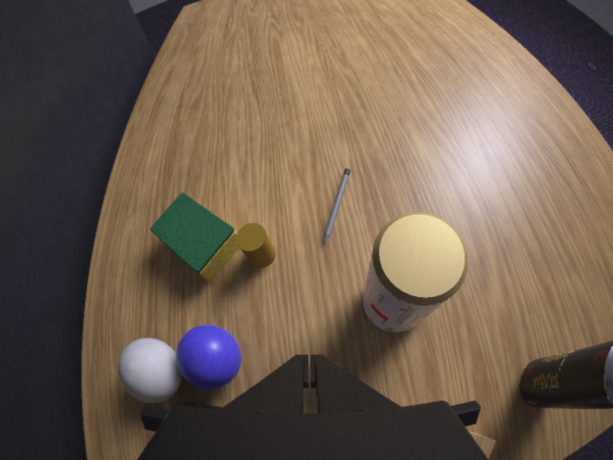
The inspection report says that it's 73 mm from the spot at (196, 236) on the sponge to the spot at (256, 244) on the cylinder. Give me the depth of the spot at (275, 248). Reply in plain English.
It's 332 mm away.
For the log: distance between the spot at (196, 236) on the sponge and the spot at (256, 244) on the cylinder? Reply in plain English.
Straight line: 73 mm.
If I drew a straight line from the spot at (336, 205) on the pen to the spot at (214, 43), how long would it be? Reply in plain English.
I get 550 mm.
